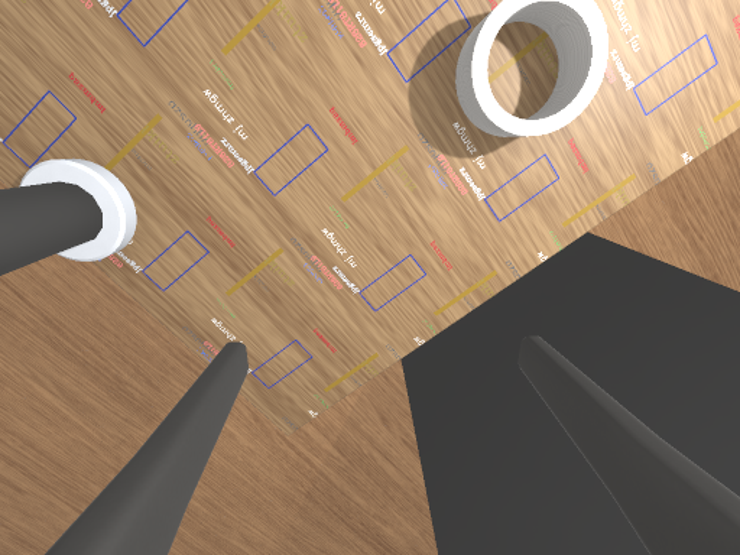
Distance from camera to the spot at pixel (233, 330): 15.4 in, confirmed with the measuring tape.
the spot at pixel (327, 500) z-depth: 62 in
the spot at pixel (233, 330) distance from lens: 15.4 in
